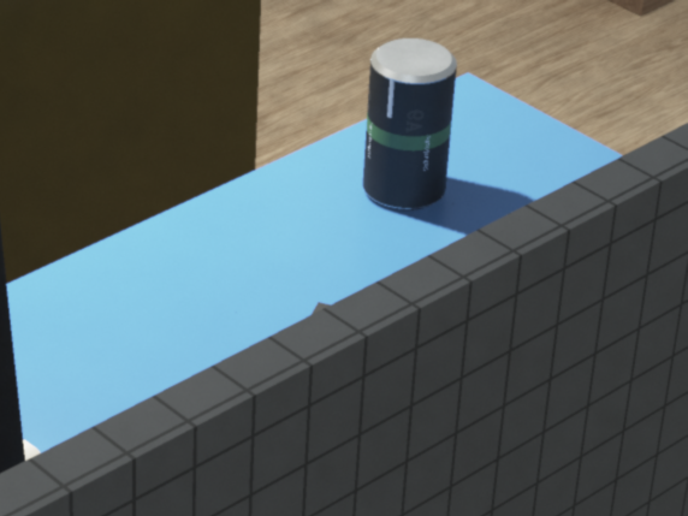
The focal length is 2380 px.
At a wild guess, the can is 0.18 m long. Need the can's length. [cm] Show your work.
Depth ≈ 184.9 cm
Opposite edges: (401, 210), (415, 38)
Apparent size = √((415 − 401)² + (210 − 38)²) = 173 px
Real size = depth × apparent size ÷ focal length = 184.9 × 173 ÷ 2380 = 13.4 cm
